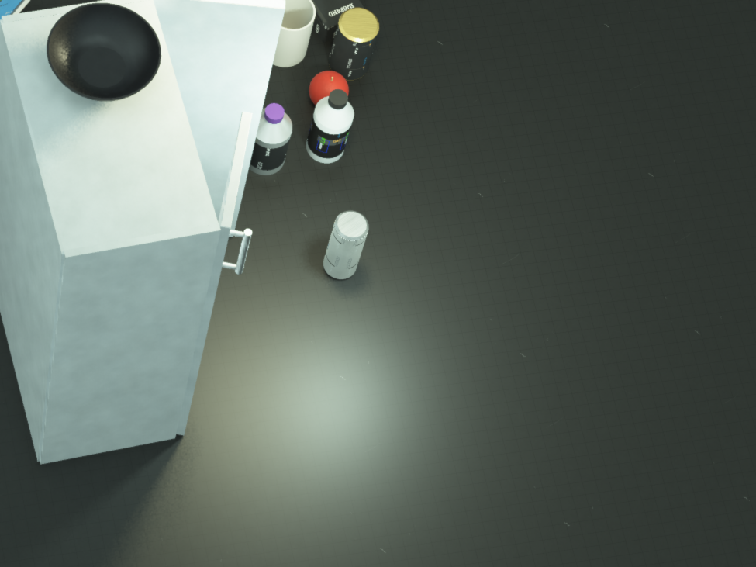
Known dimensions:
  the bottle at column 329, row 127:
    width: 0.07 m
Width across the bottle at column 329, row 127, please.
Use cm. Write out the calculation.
True span = 7.0 cm (from the question)
There's nothing to calculate: the width is 7.0 cm.
